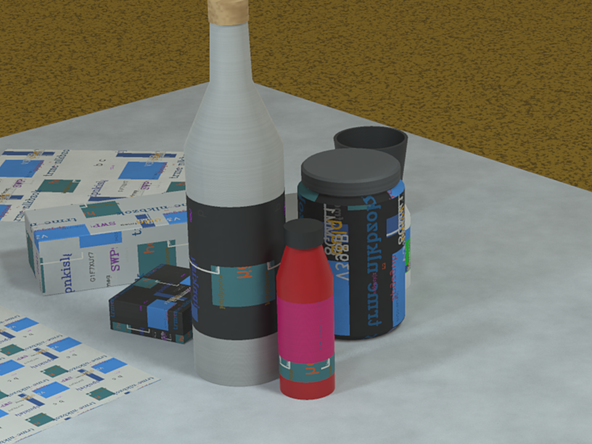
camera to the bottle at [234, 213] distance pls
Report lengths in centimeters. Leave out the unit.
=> 137
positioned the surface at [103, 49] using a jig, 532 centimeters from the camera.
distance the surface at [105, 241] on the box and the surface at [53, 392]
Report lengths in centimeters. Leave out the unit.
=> 20
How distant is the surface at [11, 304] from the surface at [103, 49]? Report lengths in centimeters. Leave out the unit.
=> 386
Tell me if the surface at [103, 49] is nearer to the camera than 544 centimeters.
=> Yes.
